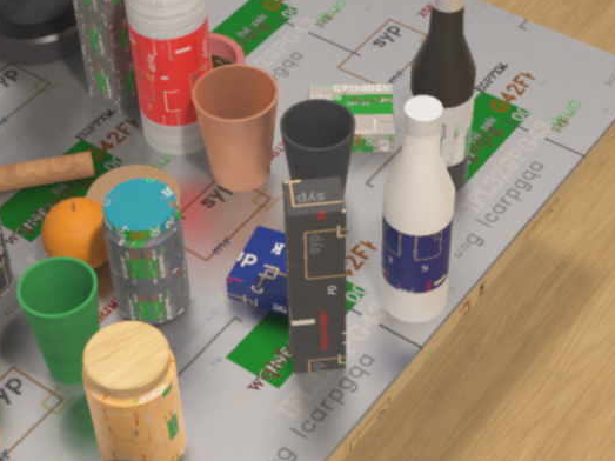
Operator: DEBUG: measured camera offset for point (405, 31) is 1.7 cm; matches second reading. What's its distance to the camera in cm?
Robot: I think there's been a mix-up: it looks like 152.5 cm, not 1.7 cm.
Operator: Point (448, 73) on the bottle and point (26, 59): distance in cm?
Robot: Approx. 49.7 cm.
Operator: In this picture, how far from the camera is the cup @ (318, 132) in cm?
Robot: Approx. 133.5 cm.
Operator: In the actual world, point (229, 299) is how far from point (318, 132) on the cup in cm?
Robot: Approx. 19 cm.
